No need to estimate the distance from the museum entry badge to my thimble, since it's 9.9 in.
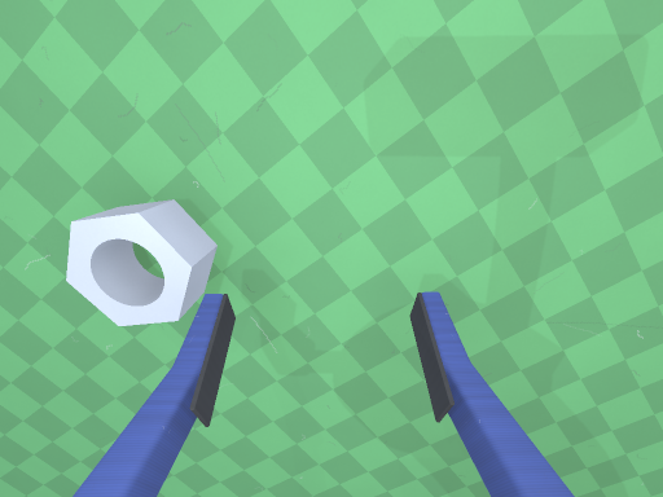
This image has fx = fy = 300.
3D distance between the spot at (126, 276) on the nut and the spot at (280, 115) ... 3.2 in
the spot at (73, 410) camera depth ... 5.9 in
